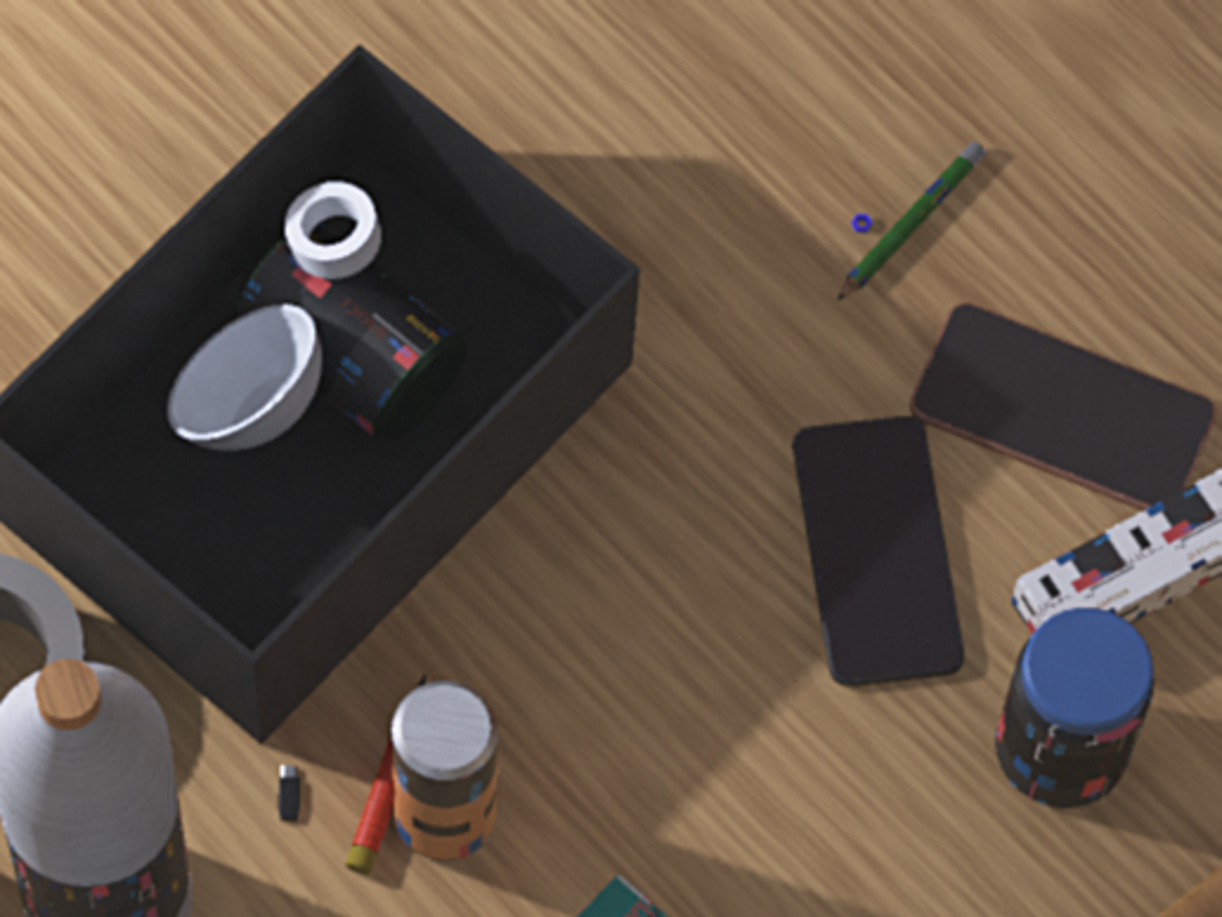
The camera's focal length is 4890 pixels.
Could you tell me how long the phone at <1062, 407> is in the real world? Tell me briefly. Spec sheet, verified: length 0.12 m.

0.12 m end to end.

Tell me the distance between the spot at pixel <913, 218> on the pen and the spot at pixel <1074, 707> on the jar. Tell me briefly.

0.27 m

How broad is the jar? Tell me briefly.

0.05 m wide.

